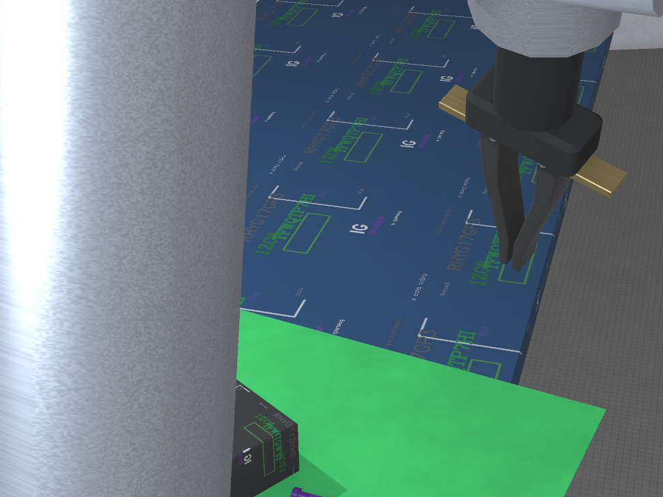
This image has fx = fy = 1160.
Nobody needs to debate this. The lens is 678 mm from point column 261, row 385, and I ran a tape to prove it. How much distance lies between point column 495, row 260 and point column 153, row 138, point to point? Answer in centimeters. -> 59.8 centimetres
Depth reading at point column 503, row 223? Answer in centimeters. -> 57.6 centimetres
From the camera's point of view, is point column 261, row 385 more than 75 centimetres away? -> nope
